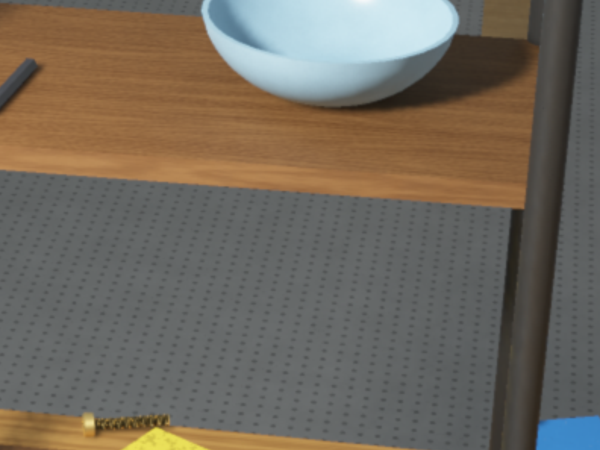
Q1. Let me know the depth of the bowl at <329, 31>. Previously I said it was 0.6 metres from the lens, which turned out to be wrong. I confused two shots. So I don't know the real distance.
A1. 1.25 metres

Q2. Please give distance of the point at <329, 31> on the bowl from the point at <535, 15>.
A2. 0.11 metres

